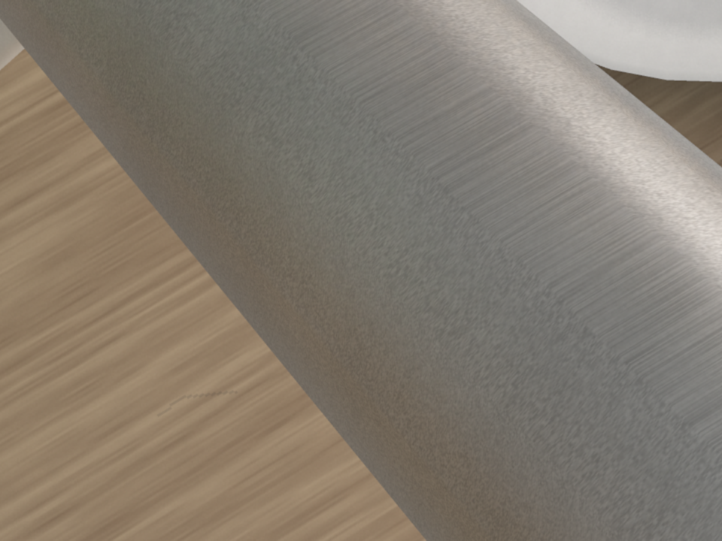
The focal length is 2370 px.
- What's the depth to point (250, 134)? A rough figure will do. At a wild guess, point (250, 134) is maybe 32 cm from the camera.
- 37 cm
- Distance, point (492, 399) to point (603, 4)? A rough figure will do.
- 39 cm
